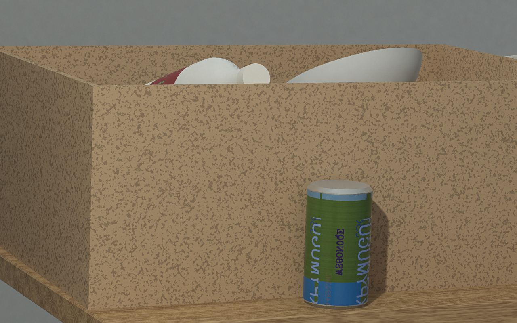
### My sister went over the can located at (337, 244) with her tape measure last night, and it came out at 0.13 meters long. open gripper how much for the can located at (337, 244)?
Approximately 0.07 meters.

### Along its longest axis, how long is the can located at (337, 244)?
0.13 meters.

